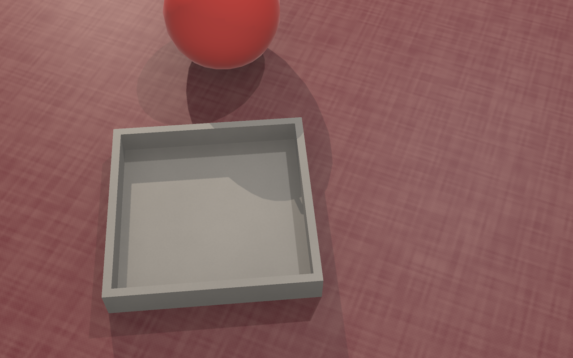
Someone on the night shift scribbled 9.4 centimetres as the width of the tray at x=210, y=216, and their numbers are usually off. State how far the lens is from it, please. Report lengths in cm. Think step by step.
Real size ≈ 10.2 cm
Edge pixels: (107, 221), (313, 205)
Size in the image = √((313 − 107)² + (221 − 205)²) = 207 px
Focal length ≈ 720 px
Distance from the camera = focal length × real size / size in the image = 720 × 10.2 / 207 = 35.5 cm
